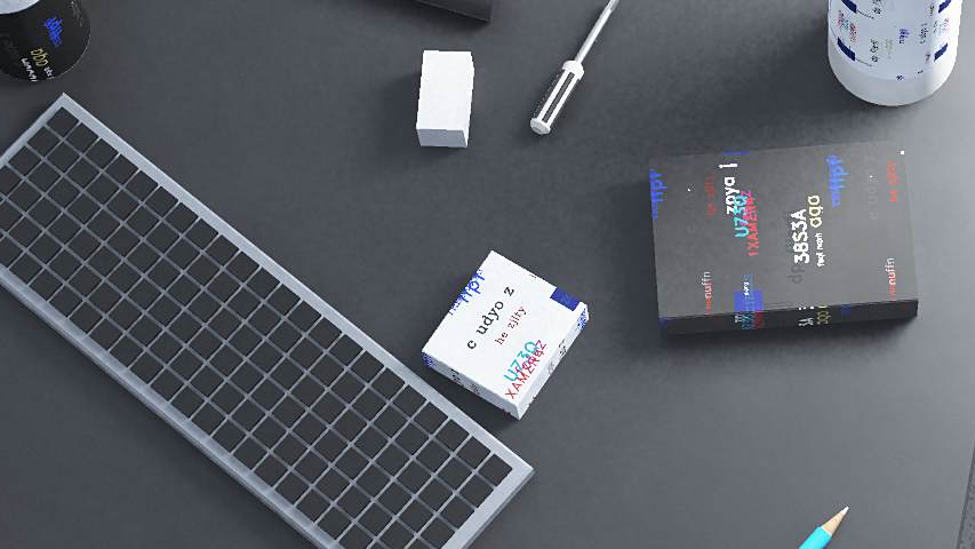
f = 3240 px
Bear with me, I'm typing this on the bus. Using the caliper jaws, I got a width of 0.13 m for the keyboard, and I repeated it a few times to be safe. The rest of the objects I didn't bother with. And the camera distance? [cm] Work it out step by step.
Real span: about 13.0 cm (your figure)
Opposite edges: (170, 425), (293, 277)
Span in pixels = sqrt((293 - 170)^2 + (425 - 277)^2) = 192 px
Distance from the camera = focal length * real span / span in pixels = 3240 * 13.0 / 192 = 219.4 cm
